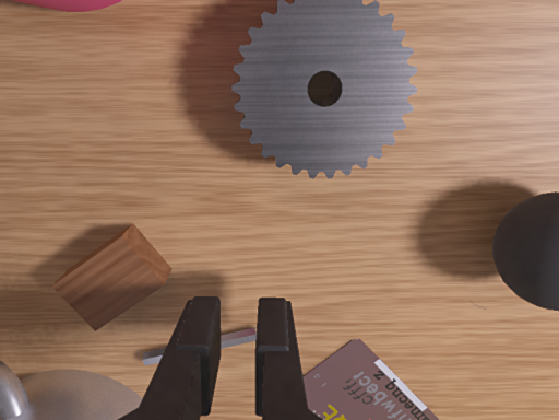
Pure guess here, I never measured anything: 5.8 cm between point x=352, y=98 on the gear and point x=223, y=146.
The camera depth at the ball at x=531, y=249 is 13.9 cm.
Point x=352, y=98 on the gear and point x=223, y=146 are 5 cm apart.
